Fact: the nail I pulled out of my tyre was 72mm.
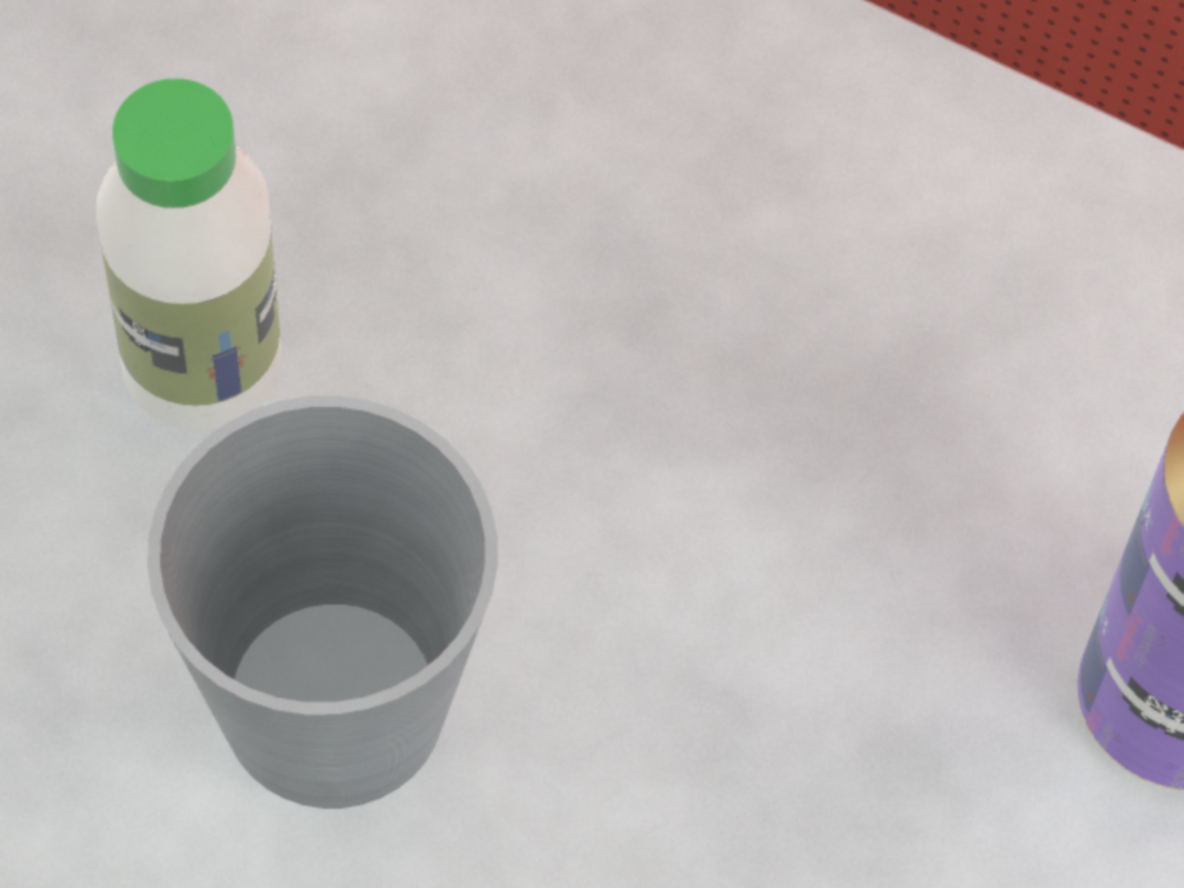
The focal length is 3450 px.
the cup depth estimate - 903mm
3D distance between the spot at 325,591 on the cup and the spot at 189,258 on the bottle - 102mm
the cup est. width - 81mm
